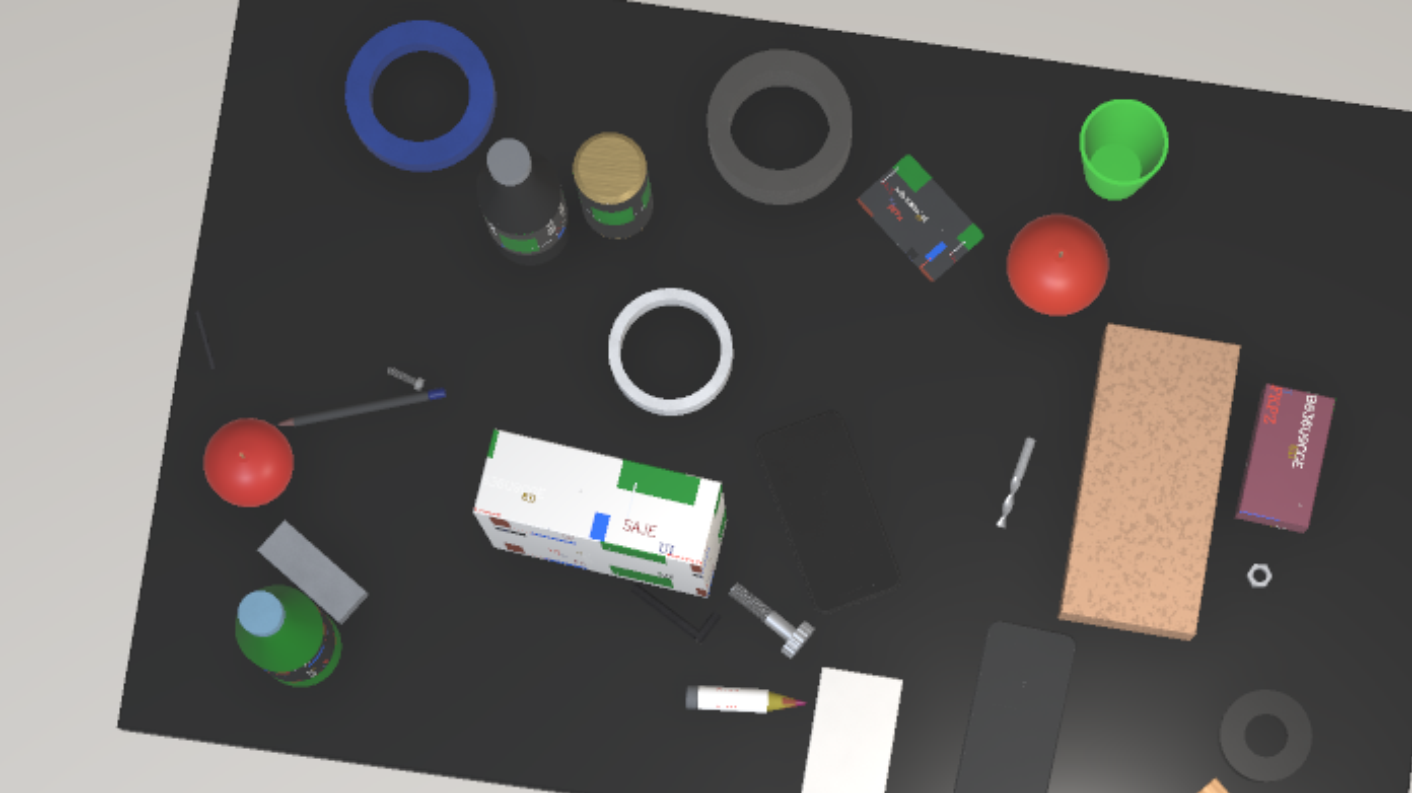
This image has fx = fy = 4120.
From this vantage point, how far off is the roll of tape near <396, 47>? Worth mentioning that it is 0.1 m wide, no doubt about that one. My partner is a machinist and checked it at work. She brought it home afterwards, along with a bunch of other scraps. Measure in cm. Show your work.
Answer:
Actual size = 10.0 cm (your figure)
Opposite edges: (345, 96), (493, 96)
Size in the image = 493 - 345 = 148 px
Distance from the camera = focal length · actual size / size in the image = 4120 · 10.0 / 148 = 278.4 cm
